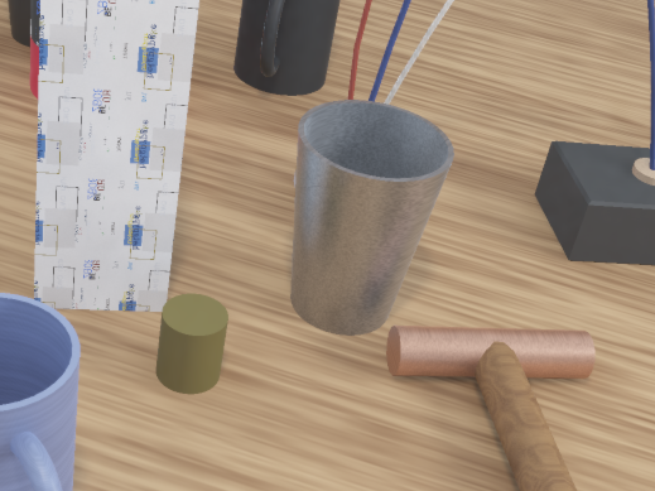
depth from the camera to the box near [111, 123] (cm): 54.2
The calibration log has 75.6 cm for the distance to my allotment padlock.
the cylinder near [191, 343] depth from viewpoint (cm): 54.8
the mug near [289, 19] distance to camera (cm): 81.2
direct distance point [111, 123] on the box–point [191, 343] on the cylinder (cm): 11.4
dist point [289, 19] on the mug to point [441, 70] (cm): 17
